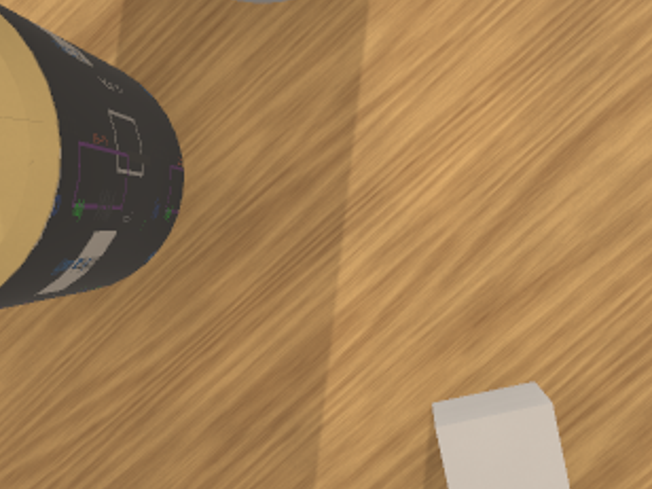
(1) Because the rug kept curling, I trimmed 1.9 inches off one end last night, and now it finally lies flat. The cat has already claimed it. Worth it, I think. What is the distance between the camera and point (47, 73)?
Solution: 8.3 inches
